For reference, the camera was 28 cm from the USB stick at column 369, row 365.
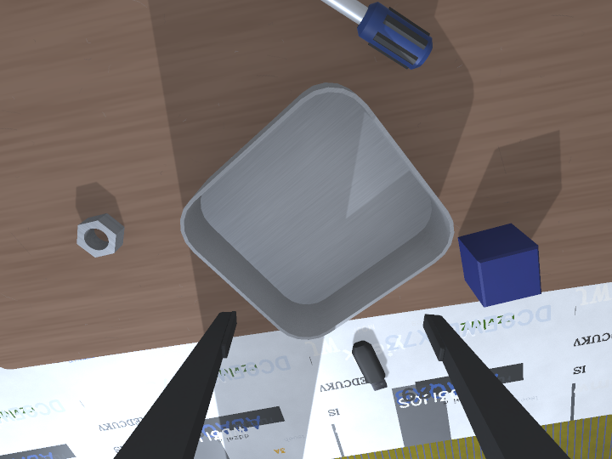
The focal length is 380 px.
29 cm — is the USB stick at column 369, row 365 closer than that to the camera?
yes
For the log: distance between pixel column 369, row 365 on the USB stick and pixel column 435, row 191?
13.6 cm
